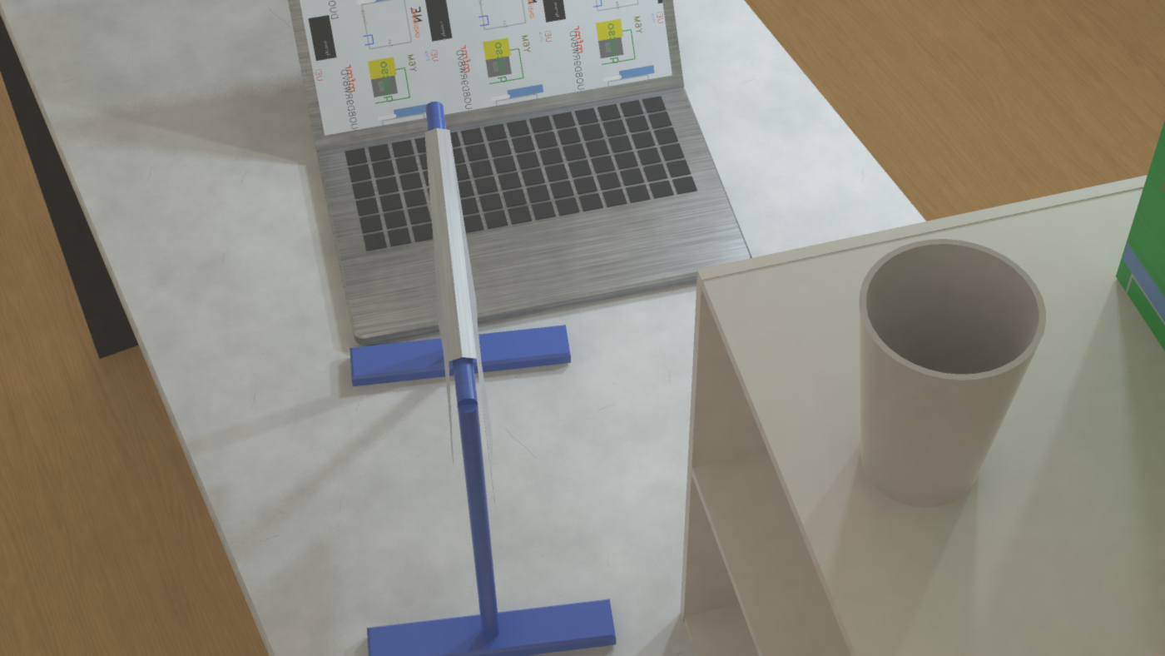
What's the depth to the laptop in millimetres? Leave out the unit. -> 1479
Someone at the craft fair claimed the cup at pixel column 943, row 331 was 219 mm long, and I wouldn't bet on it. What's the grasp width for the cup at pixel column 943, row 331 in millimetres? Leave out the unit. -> 73
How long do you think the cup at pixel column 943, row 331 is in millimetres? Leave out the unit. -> 125
